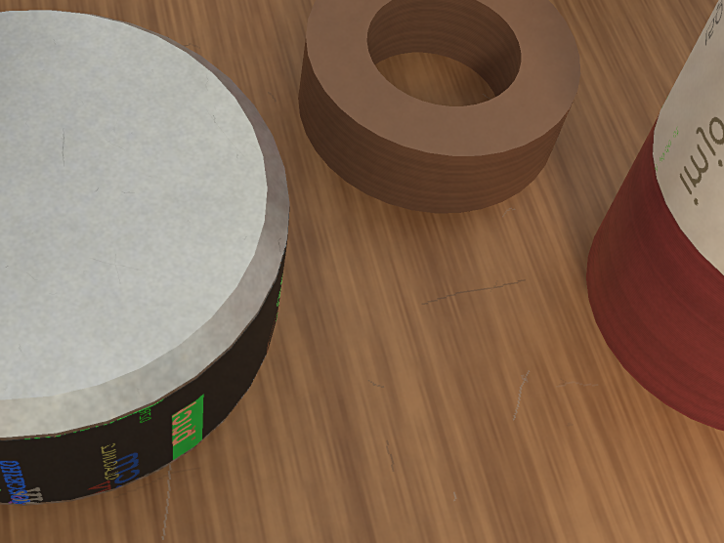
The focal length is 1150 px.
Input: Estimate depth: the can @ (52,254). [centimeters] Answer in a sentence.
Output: The camera depth at the can @ (52,254) is 17.7 centimetres.
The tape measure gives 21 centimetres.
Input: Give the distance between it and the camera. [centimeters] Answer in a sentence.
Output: The can @ (52,254) has a depth from the camera of 21 centimetres.
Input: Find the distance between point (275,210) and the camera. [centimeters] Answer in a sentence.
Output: The distance between the lens and point (275,210) is 22.4 centimetres.
